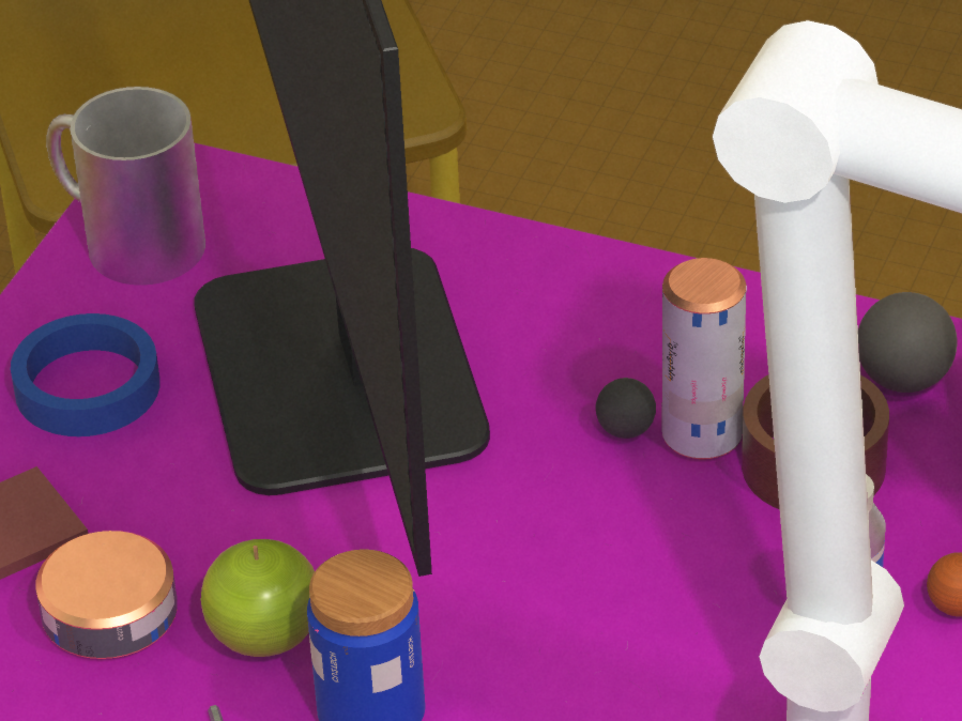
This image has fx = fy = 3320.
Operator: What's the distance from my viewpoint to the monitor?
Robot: About 2.27 m.
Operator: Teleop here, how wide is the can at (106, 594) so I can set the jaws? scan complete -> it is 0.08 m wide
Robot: 0.08 m.
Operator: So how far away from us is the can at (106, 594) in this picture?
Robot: About 1.96 m.
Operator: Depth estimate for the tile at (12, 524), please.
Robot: About 2.04 m.
